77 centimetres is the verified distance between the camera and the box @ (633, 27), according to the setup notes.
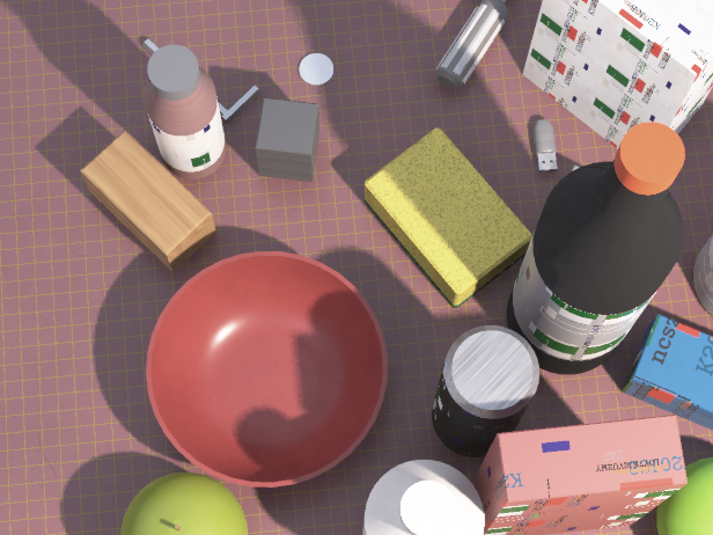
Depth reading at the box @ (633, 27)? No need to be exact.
77 centimetres
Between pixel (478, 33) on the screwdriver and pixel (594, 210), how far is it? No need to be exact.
25 centimetres
